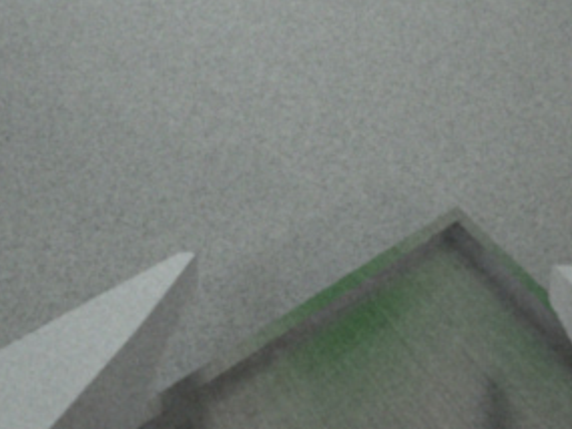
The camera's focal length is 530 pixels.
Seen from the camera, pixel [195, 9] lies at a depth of 31.1 cm.
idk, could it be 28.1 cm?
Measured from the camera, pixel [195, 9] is 31.1 cm away.
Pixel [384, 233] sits 21.8 cm from the camera.
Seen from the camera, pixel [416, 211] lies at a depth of 22.5 cm.
